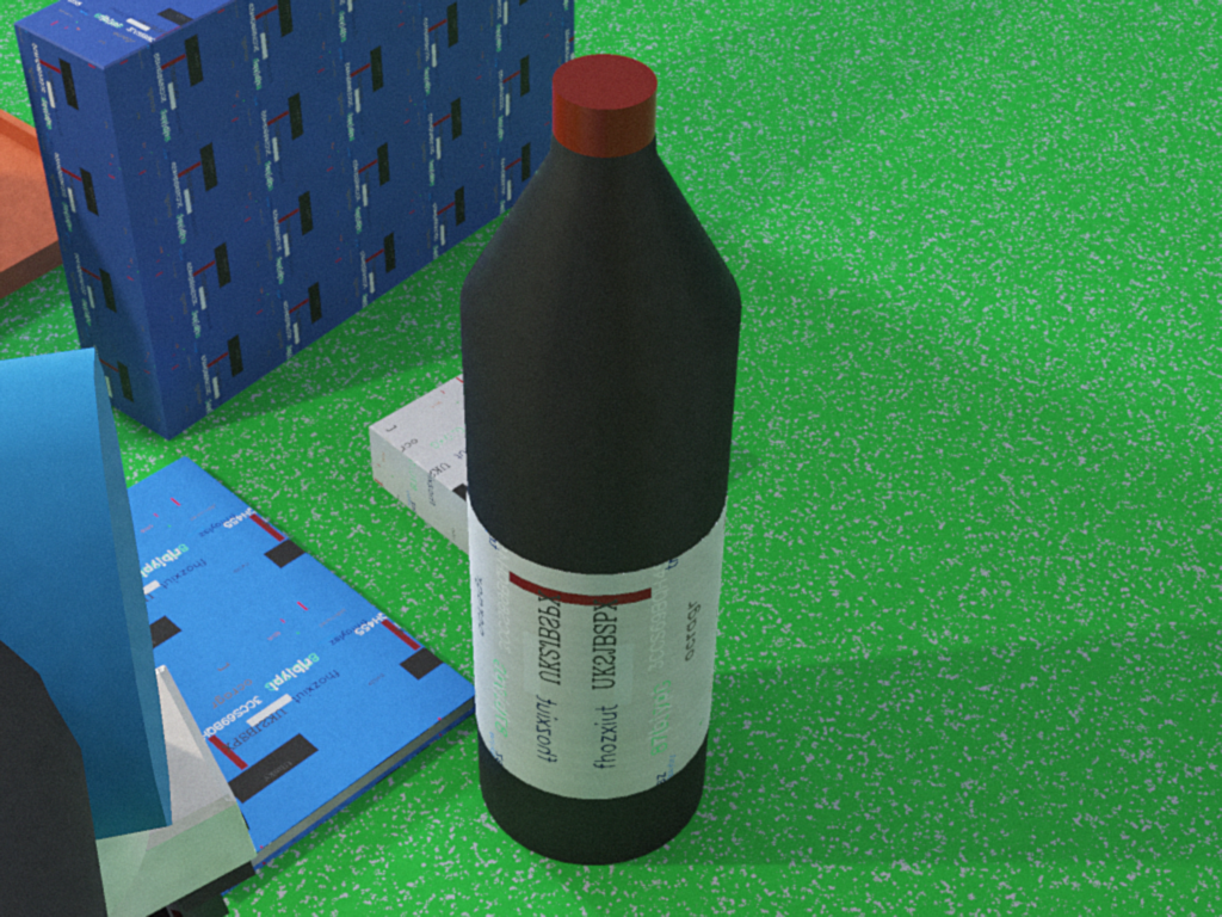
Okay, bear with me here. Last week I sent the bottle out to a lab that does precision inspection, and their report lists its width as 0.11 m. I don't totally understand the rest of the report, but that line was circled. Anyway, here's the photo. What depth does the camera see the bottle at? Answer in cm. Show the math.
True span ≈ 11.0 cm, as given
Endpoints: (466, 459), (729, 459)
Span in pixels = 729 - 466 = 263 px
Focal length ≈ 1990 px
Depth = focal length × true span / span in pixels = 1990 × 11.0 / 263 = 83.2 cm
